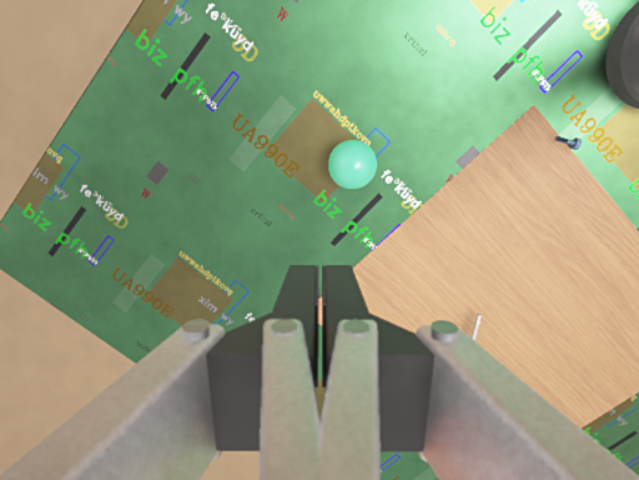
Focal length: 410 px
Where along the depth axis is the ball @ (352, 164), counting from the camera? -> 32cm.
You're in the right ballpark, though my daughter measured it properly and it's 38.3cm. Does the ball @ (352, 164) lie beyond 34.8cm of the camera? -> Yes.
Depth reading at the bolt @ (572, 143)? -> 40.6cm.
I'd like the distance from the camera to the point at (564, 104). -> 40.3cm.
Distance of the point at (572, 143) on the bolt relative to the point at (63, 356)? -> 158.7cm.
